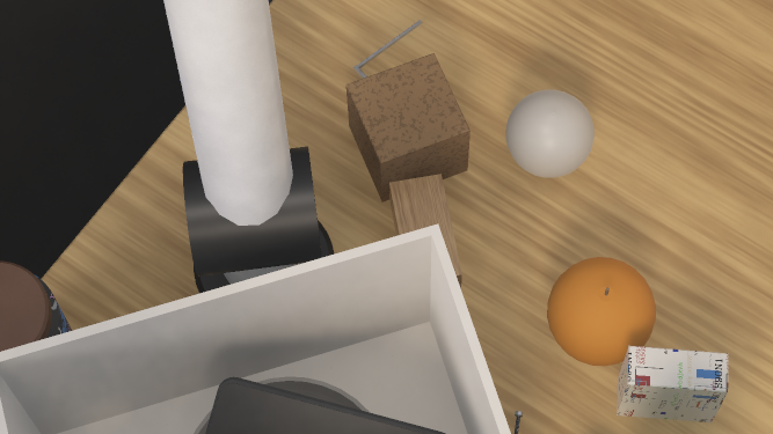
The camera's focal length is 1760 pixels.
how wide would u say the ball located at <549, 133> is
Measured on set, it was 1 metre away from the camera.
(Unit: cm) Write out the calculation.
Depth = 100.0 cm (given)
Edge pixels: (518, 164), (581, 101)
Size in the image = √((581 - 518)² + (164 - 101)²) = 89 px
True size = depth · size in the image / focal length = 100.0 · 89 / 1760 = 5.1 cm
